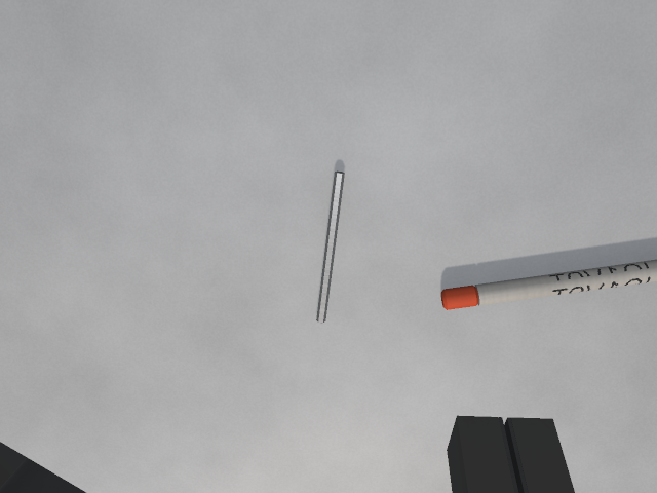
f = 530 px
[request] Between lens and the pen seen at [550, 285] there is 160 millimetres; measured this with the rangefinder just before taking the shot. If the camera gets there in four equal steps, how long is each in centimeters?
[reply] 4 cm
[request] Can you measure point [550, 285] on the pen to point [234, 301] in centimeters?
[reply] 9.9 cm
